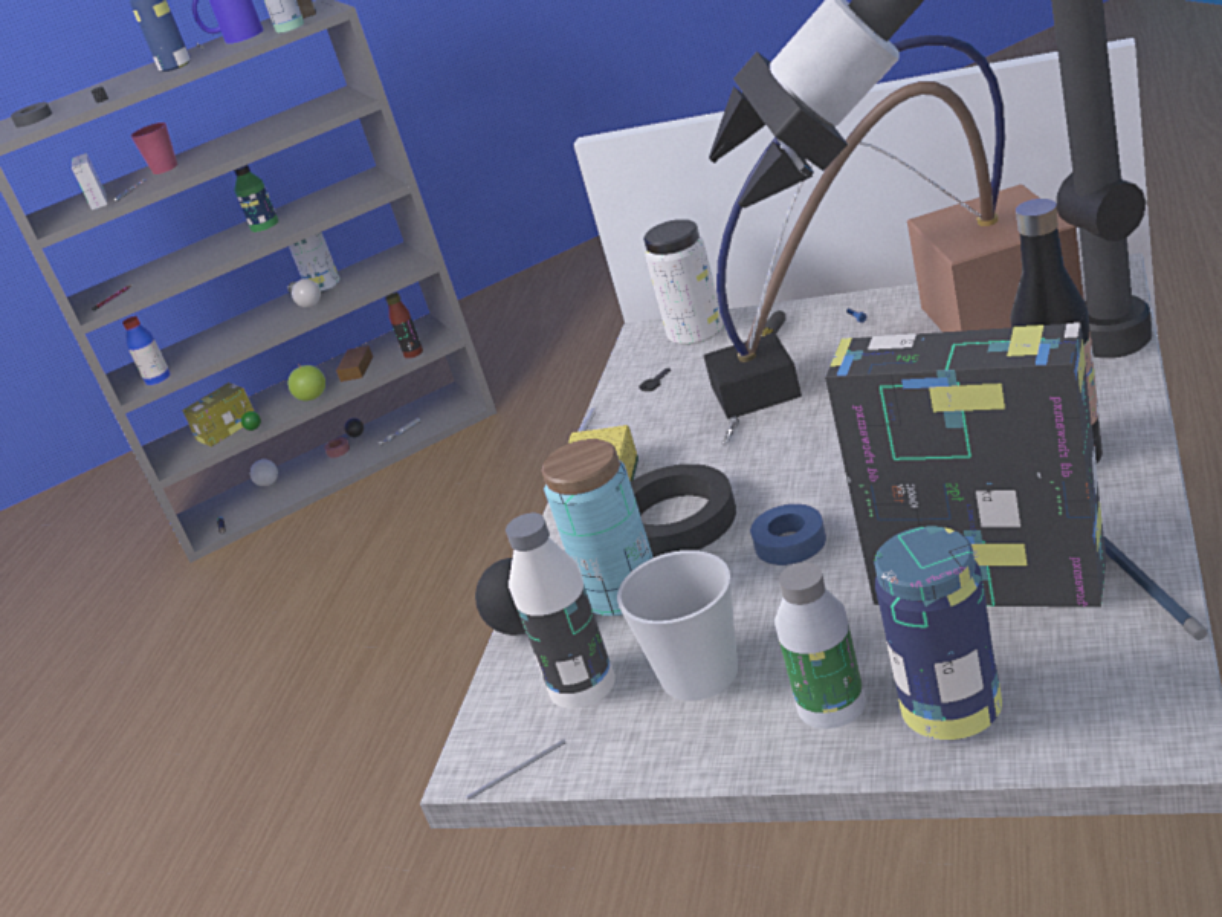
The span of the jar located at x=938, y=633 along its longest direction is 5.8 inches.
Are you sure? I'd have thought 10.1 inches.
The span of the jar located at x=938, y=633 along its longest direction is 5.8 inches.
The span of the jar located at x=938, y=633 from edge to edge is 2.6 inches.
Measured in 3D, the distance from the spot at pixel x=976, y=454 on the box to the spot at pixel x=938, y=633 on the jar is 6 inches.
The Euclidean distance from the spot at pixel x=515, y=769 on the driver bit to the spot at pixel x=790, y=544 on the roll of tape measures 11.6 inches.
